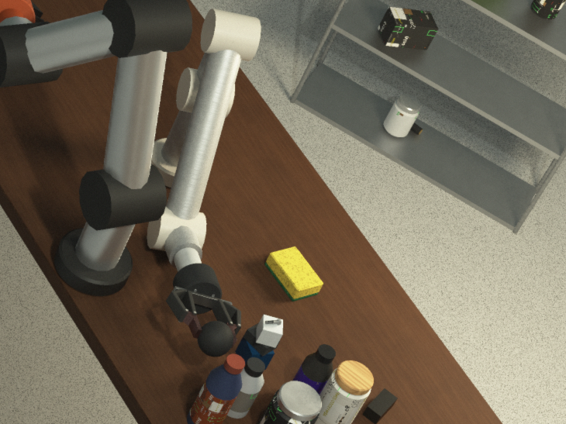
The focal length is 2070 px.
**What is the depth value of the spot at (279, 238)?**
Its depth is about 3.6 metres.

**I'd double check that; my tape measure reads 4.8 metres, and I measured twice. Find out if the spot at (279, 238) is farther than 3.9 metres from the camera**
yes

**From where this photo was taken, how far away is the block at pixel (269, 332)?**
The camera is 4.3 metres from the block at pixel (269, 332).

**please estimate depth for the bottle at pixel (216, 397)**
That's 4.2 metres.

